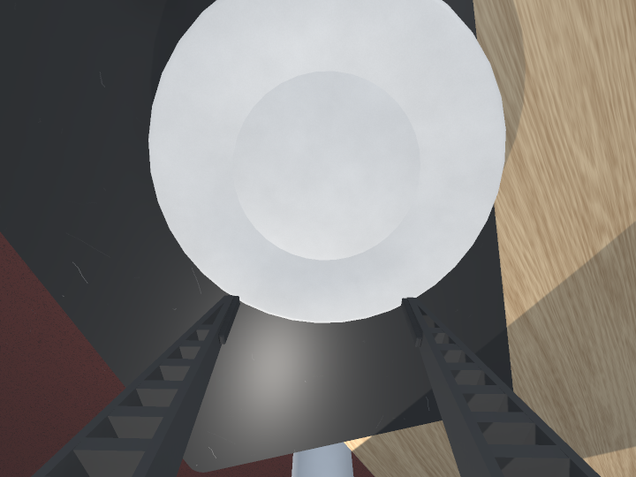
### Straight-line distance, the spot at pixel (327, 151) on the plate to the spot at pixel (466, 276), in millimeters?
174

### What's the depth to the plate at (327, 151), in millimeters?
231

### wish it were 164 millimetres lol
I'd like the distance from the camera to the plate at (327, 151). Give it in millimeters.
231

